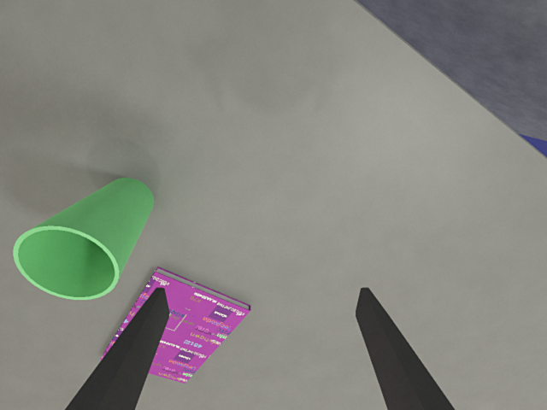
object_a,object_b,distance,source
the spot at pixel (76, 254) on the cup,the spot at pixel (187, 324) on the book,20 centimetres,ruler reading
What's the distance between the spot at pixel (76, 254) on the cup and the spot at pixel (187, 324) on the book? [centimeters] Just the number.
20
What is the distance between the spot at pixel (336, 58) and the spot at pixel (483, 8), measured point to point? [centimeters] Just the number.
53.2
